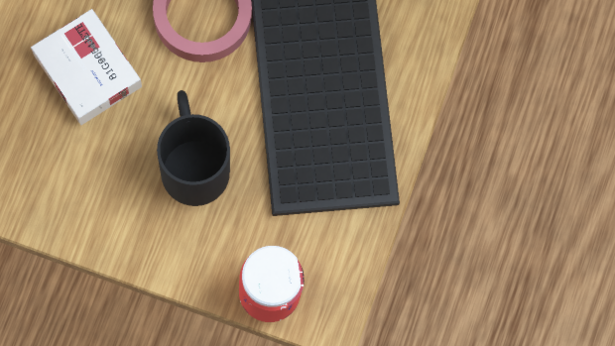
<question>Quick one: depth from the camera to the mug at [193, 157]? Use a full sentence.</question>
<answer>The mug at [193, 157] has a depth from the camera of 151 centimetres.</answer>
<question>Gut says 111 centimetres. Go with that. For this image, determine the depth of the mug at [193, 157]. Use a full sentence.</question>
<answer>The camera depth at the mug at [193, 157] is 151 centimetres.</answer>
